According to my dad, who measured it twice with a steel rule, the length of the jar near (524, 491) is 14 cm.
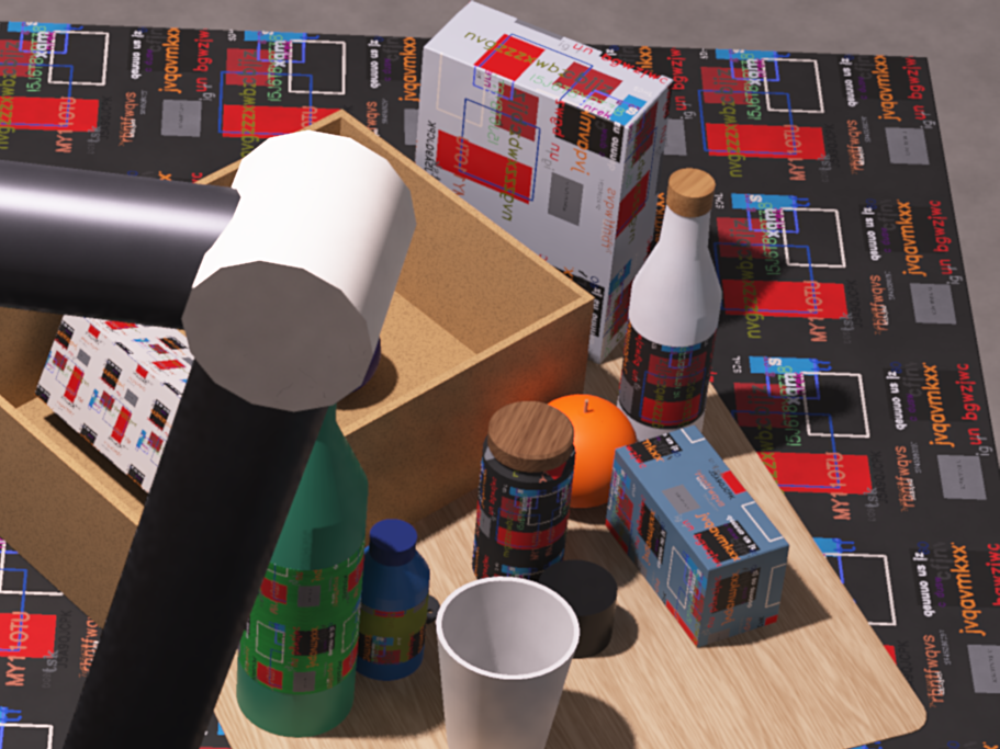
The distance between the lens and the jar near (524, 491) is 292 cm.
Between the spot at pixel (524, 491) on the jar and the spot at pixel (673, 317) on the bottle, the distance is 20 cm.
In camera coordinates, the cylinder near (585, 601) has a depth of 294 cm.
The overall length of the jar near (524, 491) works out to 14 cm.
